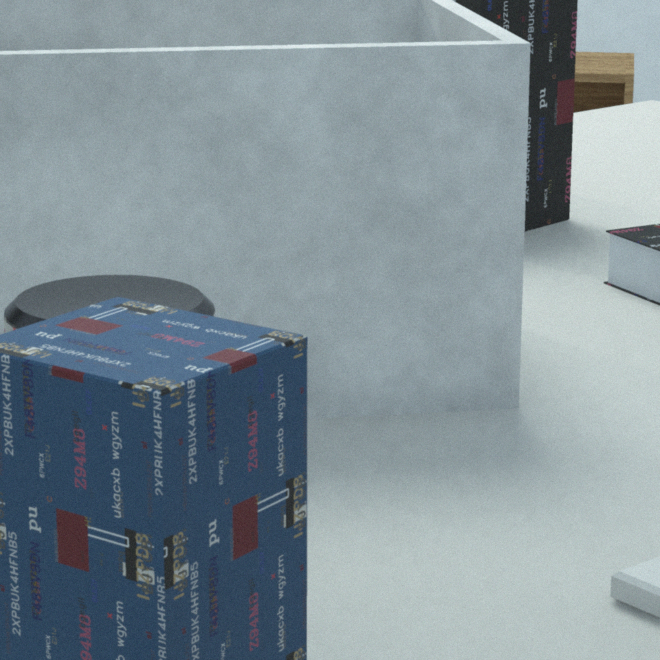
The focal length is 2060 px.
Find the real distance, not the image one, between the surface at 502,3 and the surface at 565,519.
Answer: around 19.4 in
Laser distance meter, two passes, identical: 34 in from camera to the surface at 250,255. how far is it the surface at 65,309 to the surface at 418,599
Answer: around 6.2 in
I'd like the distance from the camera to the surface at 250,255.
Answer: 34 in
